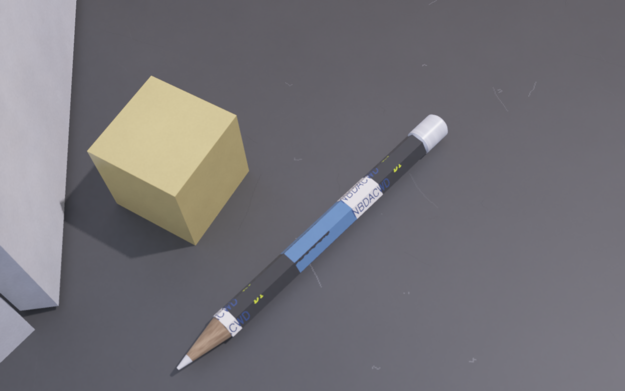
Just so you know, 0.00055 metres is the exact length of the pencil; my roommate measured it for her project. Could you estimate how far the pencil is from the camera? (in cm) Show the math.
0.00055 metres can't be right, so I'll go by the picture.
Real span ≈ 13.8 cm
Opposite edges: (177, 368), (443, 121)
Span in the image = √((443 - 177)² + (368 - 121)²) = 363 px
Focal length ≈ 720 px
Depth = focal length · real span / span in the image = 720 · 13.8 / 363 = 27.4 cm
